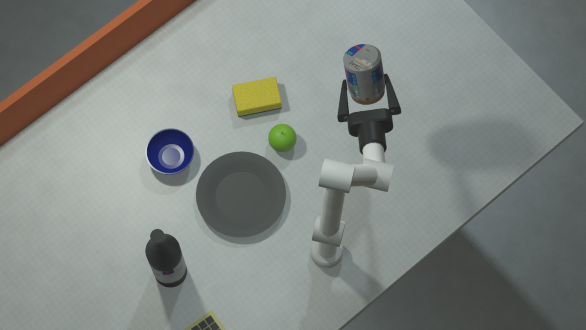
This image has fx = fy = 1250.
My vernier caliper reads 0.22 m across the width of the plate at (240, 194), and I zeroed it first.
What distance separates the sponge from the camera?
approximately 3.11 m
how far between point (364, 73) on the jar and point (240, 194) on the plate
approximately 0.47 m
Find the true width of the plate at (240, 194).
0.22 m
